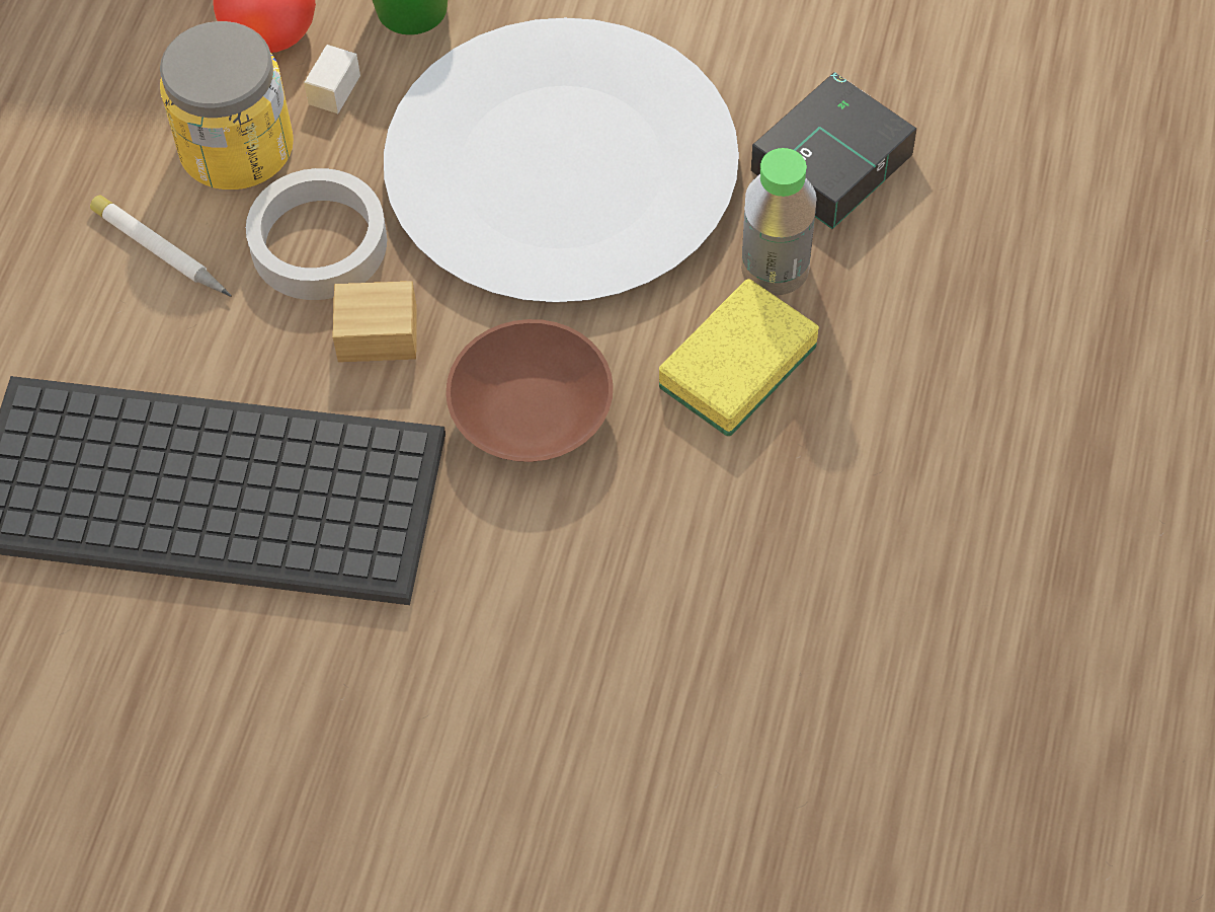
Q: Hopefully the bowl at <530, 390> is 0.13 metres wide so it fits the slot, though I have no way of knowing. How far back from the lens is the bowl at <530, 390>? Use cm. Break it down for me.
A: Real size: about 11.1 cm
Edge pixels: (446, 390), (612, 390)
Size in the image = 612 - 446 = 166 px
Focal length: about 2280 px
Distance = focal length * real size / size in the image = 2280 * 11.1 / 166 = 152.5 cm
